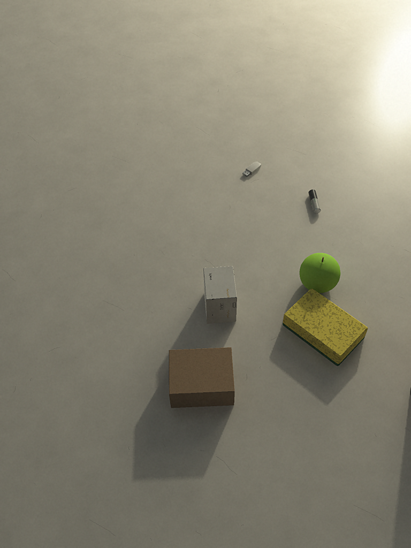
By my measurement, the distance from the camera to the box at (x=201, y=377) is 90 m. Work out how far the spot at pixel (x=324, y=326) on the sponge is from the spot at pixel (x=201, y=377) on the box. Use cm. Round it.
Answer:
22 centimetres
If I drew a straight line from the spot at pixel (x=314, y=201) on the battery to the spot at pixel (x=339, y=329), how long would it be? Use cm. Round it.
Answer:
29 centimetres
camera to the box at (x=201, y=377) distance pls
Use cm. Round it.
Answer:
I think there's been a mix-up: it looks like 90 centimetres, not 90 m.
